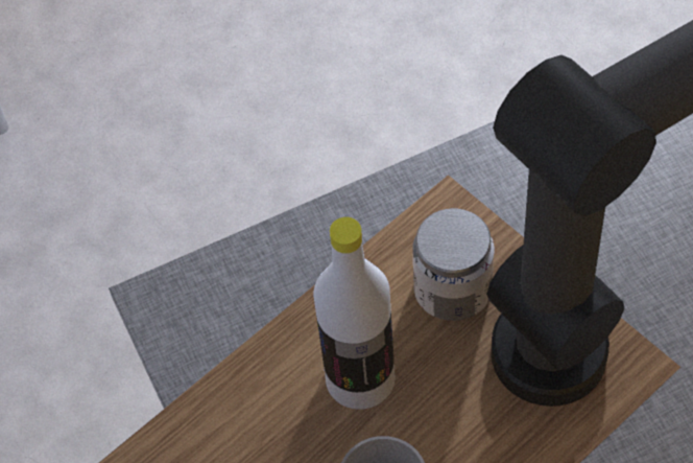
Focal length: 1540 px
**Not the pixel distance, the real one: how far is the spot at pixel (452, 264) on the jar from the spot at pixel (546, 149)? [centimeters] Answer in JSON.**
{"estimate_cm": 35}

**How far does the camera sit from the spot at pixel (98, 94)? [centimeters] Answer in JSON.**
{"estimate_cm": 272}

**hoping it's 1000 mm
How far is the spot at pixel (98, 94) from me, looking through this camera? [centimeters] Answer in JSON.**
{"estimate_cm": 272}

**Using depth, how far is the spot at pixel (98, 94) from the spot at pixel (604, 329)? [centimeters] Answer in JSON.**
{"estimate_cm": 137}

